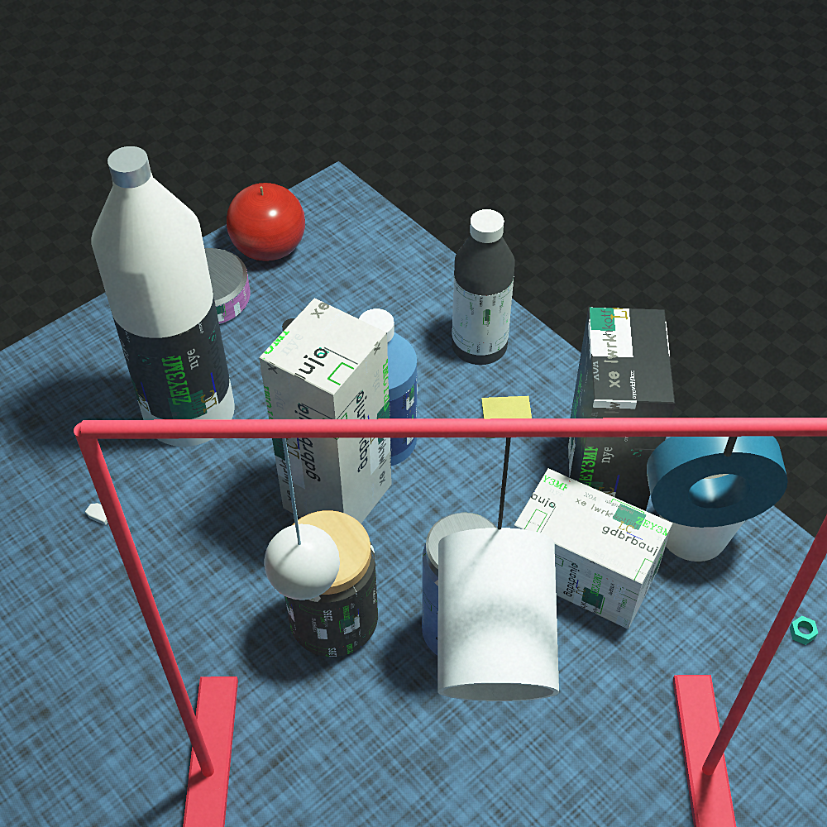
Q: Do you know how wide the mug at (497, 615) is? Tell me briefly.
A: About 64 millimetres.
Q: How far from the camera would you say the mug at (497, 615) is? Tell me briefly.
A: Its depth is about 637 millimetres.
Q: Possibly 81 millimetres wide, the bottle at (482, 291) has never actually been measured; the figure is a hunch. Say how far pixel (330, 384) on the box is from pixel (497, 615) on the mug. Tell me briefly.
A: About 319 millimetres, straight-line.
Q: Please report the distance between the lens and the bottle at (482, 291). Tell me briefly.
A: 1113 millimetres.
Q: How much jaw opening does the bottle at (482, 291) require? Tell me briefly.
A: About 54 millimetres across.
